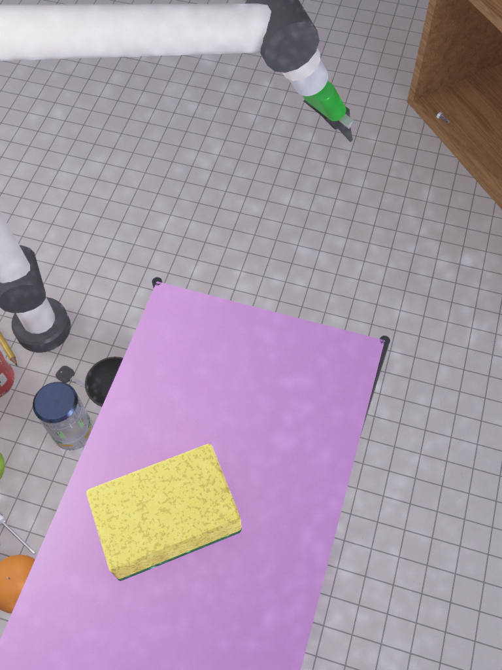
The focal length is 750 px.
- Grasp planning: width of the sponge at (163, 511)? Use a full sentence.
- The true width of the sponge at (163, 511) is 9.5 cm.
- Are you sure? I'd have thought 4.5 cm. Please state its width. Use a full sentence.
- In reality, the sponge at (163, 511) is 9.5 cm wide.
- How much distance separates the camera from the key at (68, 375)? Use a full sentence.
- The key at (68, 375) sits 124.1 cm from the camera.
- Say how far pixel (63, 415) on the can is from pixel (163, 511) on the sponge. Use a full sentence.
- The Euclidean distance from pixel (63, 415) on the can to pixel (163, 511) on the sponge measures 59.4 cm.
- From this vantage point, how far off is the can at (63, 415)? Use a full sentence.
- The depth at the can at (63, 415) is 107.7 cm.
